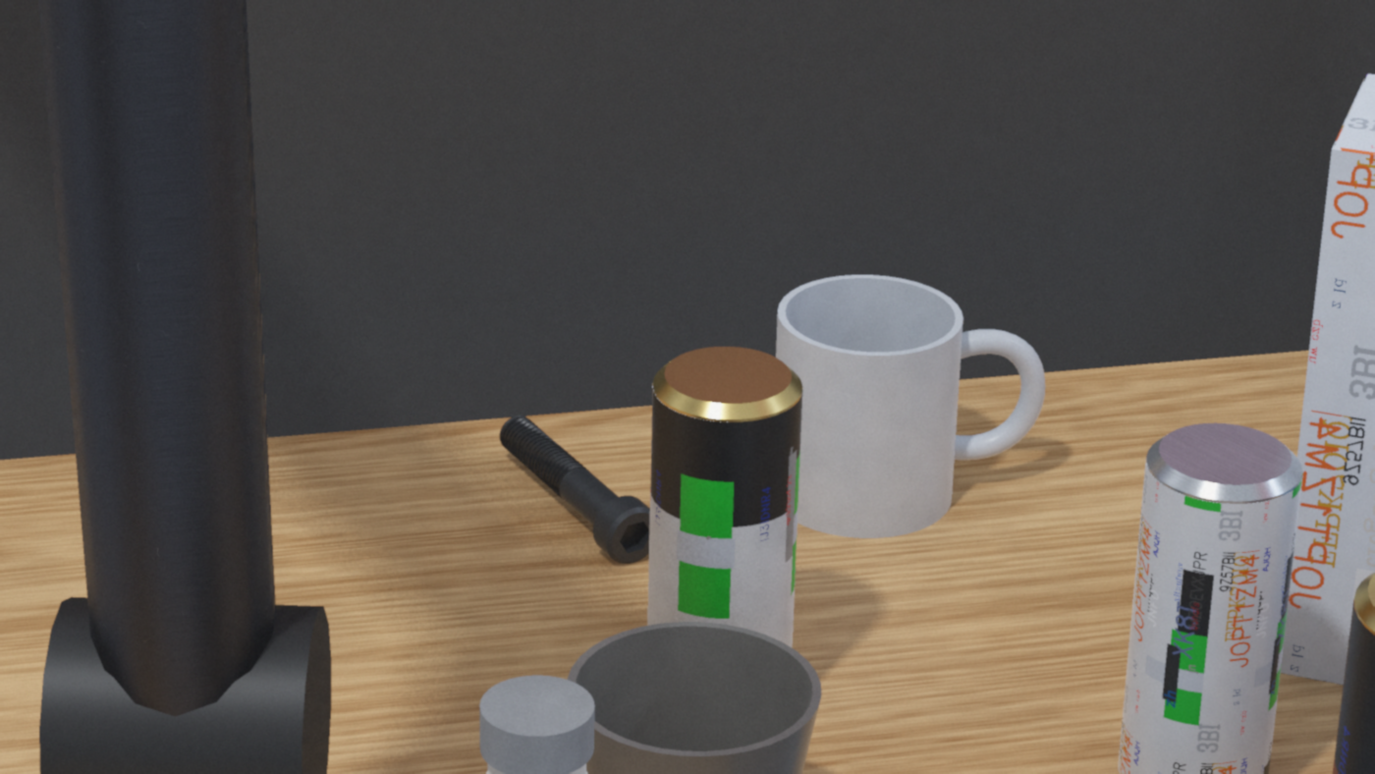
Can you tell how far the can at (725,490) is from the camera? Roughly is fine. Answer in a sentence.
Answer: The depth is 1.3 m.
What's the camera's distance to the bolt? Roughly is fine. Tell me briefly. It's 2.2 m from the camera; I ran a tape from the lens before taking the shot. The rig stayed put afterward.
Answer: 2.2 m.
